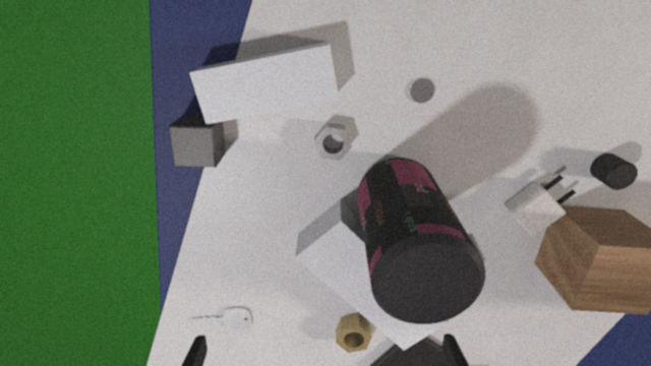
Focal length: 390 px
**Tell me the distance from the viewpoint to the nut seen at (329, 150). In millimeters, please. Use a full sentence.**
The distance from the camera to the nut seen at (329, 150) is 307 millimeters.

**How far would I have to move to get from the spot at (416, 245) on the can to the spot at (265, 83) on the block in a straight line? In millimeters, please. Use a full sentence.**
A straight line from the spot at (416, 245) on the can to the spot at (265, 83) on the block would be 148 millimeters long.

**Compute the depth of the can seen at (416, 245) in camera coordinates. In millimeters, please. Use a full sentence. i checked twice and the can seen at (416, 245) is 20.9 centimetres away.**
The can seen at (416, 245) is at a depth of 209 millimeters.

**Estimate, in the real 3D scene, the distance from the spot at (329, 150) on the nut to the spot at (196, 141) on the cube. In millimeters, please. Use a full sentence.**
A string stretched from the spot at (329, 150) on the nut to the spot at (196, 141) on the cube would measure 100 millimeters.

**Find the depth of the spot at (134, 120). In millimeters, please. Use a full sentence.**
Seen from the camera, the spot at (134, 120) lies at a depth of 1031 millimeters.

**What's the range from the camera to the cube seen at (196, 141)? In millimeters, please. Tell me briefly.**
The cube seen at (196, 141) sits 280 millimeters from the camera.

